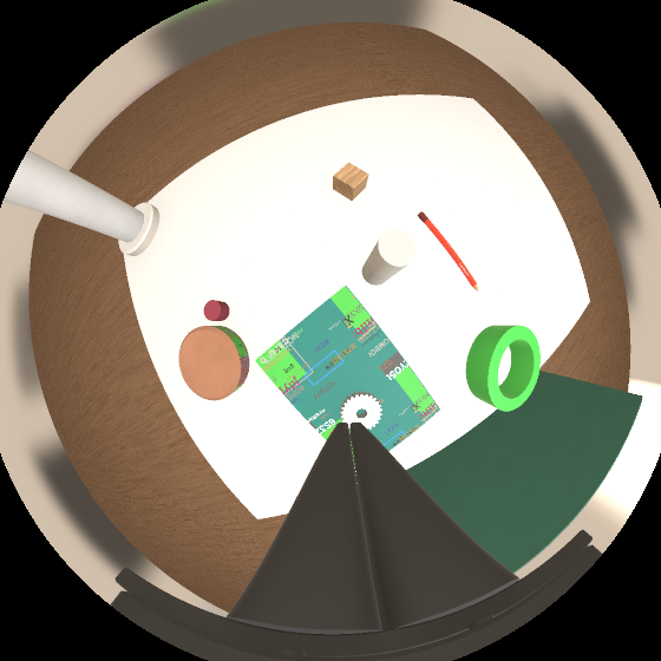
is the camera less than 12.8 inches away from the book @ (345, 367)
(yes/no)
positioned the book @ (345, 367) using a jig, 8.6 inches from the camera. Yes.
